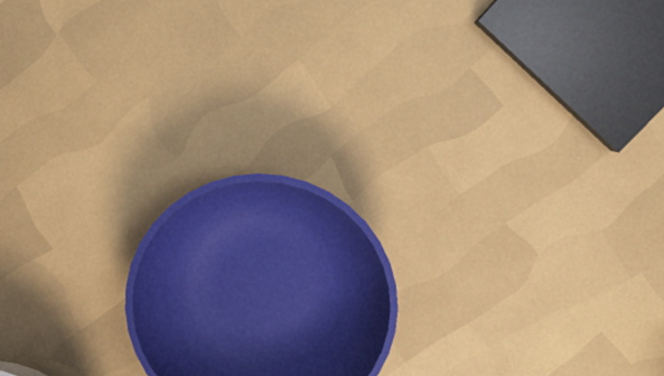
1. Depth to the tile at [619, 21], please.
27 centimetres
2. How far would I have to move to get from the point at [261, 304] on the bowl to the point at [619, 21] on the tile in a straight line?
18.7 centimetres
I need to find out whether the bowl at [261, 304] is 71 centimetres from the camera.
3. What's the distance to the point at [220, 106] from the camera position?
27.6 centimetres
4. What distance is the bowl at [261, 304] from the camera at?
28.5 centimetres
